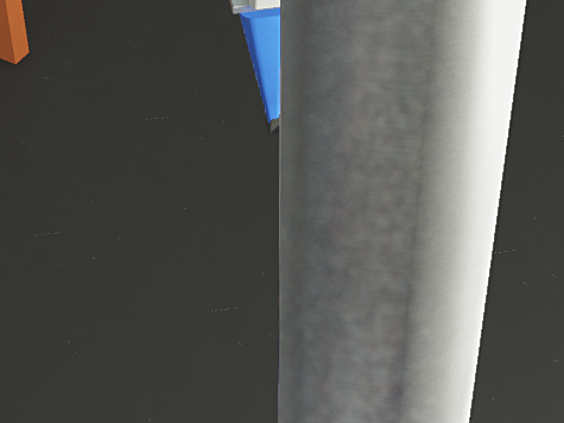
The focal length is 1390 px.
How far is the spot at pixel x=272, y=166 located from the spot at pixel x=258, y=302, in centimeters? about 28.3 cm
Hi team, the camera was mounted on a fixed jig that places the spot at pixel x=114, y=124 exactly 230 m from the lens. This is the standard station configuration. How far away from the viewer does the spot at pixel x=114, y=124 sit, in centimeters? 230 m can't be right. It looks like about 225.2 cm.
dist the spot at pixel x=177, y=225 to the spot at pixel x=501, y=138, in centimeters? about 168 cm
